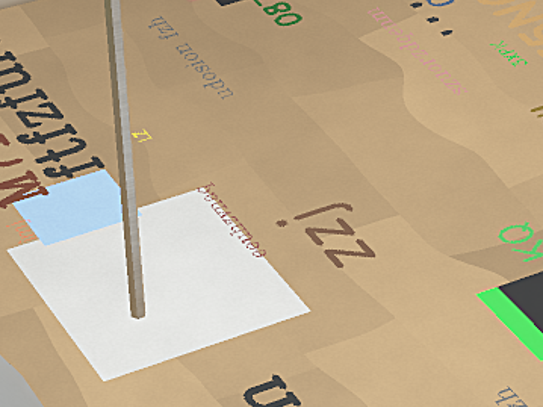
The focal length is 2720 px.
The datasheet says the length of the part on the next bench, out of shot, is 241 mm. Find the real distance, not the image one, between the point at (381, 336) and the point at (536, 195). 74 mm
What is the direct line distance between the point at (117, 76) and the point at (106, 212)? 190 mm
